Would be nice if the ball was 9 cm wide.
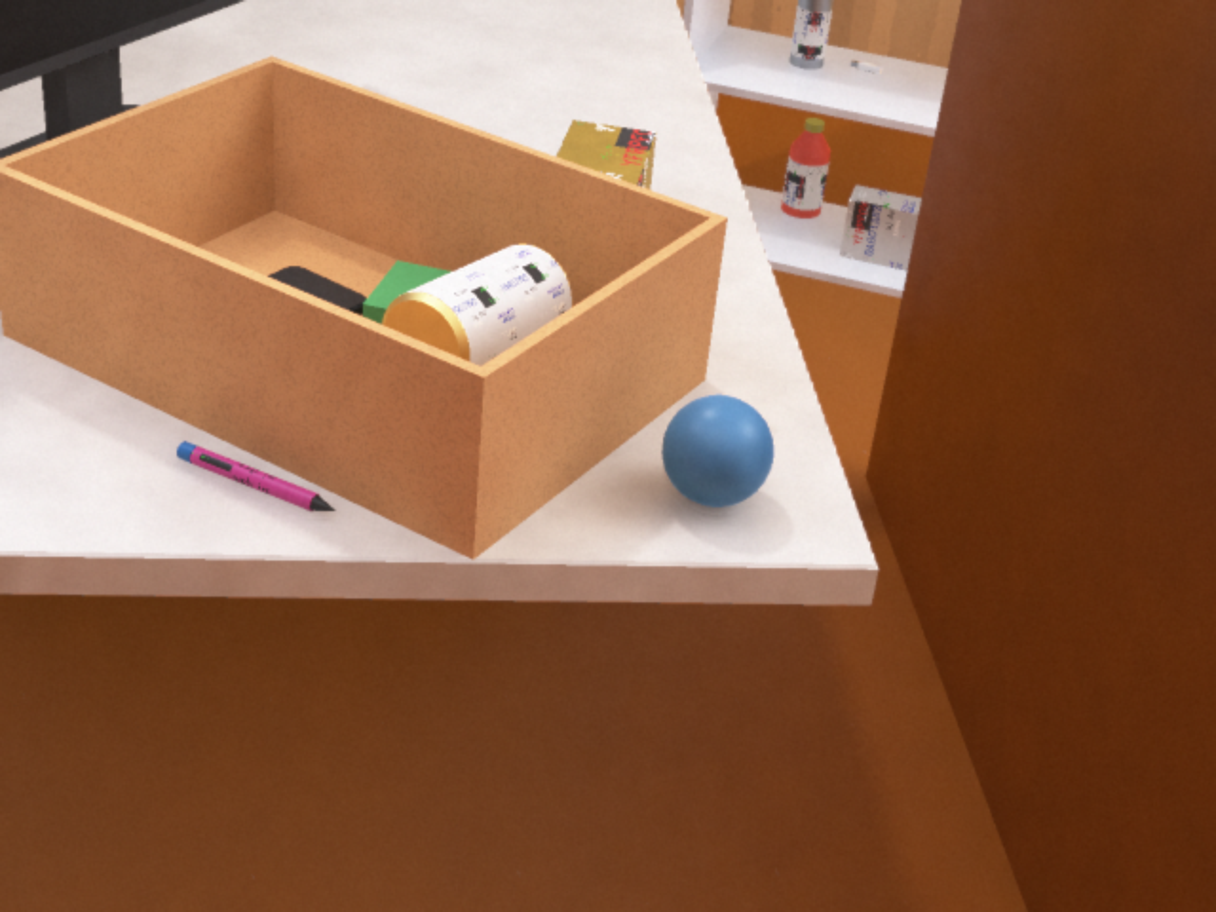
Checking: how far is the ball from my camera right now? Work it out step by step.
True size ≈ 6.5 cm
Edges: (662, 451), (774, 451)
Size in pixels = 774 - 662 = 112 px
Focal length ≈ 1800 px
Depth = focal length × true size / size in pixels = 1800 × 6.5 / 112 = 104.5 cm
